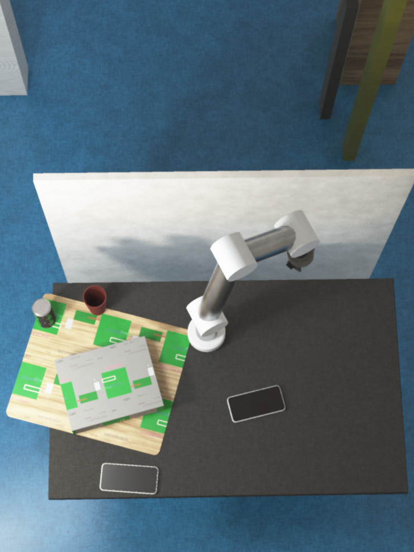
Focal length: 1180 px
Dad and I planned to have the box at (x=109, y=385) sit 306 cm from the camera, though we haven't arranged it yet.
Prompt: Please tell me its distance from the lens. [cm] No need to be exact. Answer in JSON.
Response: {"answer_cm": 331}

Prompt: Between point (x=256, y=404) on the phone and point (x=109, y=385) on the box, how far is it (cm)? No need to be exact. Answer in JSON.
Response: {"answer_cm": 42}

